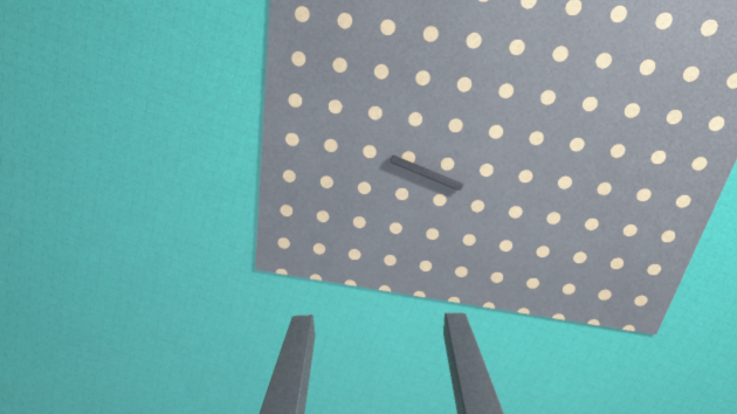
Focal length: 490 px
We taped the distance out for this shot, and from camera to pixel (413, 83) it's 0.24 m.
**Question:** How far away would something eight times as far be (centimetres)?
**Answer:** Going by the figure you gave, it's 192 cm.

